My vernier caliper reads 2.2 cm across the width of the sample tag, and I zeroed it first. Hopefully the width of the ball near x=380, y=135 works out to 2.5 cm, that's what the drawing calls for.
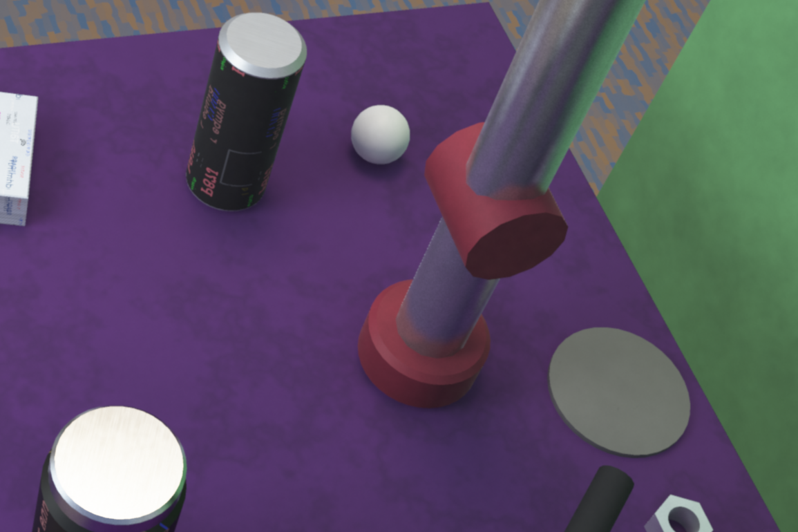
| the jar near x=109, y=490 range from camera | 69 cm. |
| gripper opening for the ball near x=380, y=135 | 3.8 cm. |
